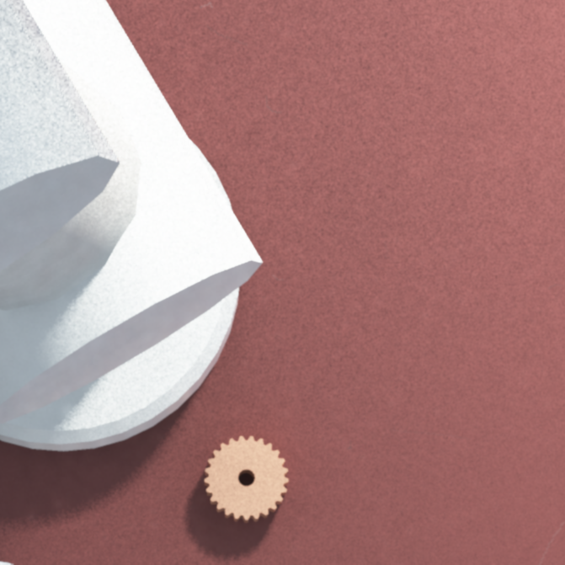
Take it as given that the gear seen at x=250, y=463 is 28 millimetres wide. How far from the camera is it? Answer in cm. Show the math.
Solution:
Actual size ≈ 2.8 cm, as given
Edges: (205, 479), (288, 479)
Size in the image = 288 - 205 = 83 px
Focal length ≈ 3000 px
Distance from the camera = focal length * actual size / size in the image = 3000 * 2.8 / 83 = 101.2 cm
